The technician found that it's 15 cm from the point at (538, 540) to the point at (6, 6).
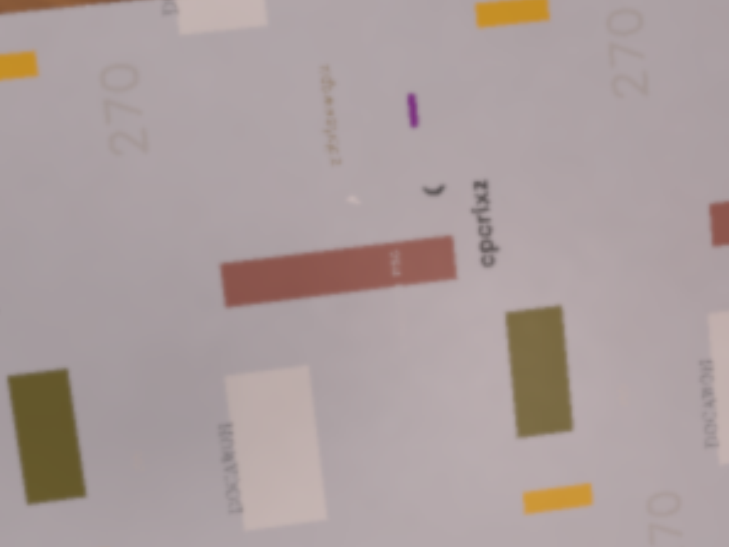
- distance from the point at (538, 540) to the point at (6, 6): 15 cm
